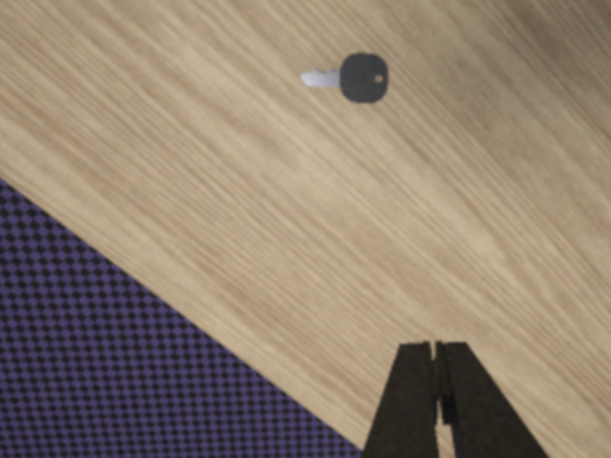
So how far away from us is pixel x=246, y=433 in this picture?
Approximately 48.8 inches
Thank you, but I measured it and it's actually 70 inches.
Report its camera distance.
70 inches
